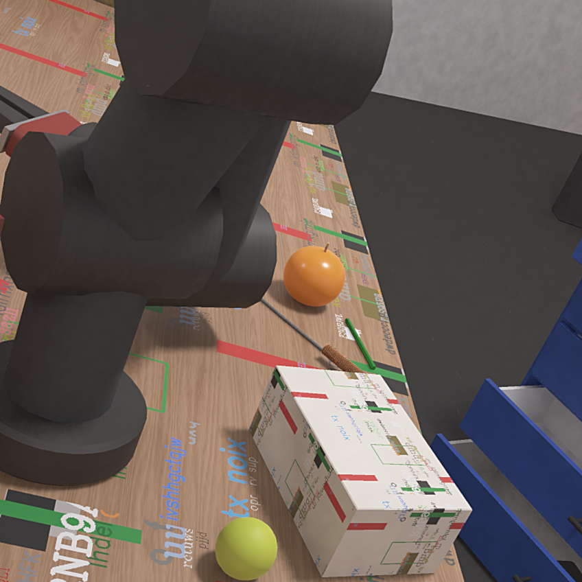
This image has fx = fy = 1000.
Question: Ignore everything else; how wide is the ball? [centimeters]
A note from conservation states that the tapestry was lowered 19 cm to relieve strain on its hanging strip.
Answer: 3.9 cm, roughly.

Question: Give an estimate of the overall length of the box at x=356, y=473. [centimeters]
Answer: Somewhere around 17.2 cm.

